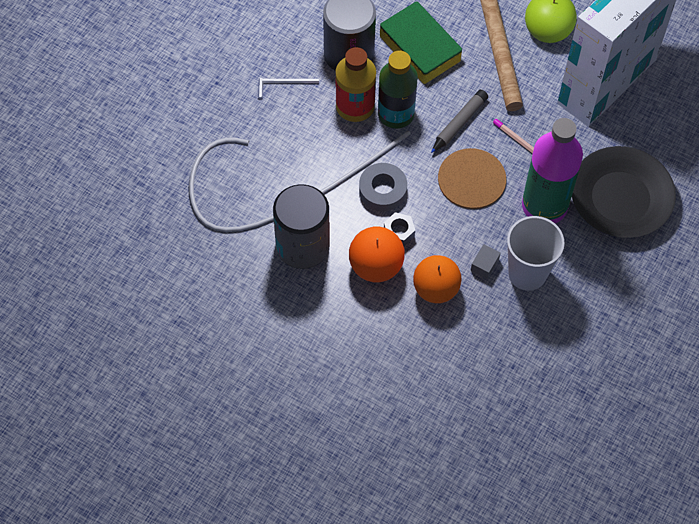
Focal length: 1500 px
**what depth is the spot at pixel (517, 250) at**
Approximately 2.03 metres.

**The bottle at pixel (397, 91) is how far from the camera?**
Estimated at 2.06 metres.

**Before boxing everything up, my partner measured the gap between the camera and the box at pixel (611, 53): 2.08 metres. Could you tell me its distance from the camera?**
Based on your figure, 2.08 metres.

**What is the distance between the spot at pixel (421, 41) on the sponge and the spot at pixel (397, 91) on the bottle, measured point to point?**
Straight line: 0.16 metres.

